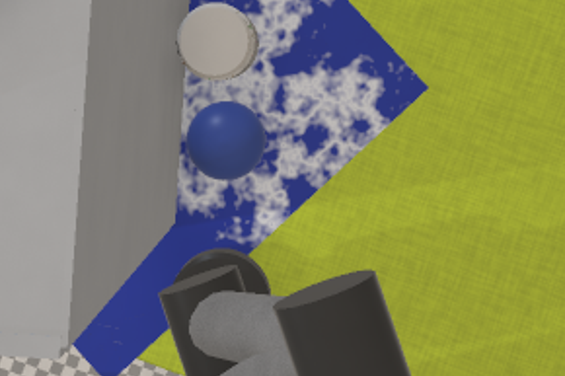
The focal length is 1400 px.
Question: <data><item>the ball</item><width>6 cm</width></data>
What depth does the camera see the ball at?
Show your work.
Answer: Physical size ≈ 6.0 cm (your figure)
Endpoints: (188, 141), (263, 141)
Size in the image = 263 − 188 = 75 px
Distance from the camera = focal length × physical size ÷ size in the image = 1400 × 6.0 ÷ 75 = 112.0 cm
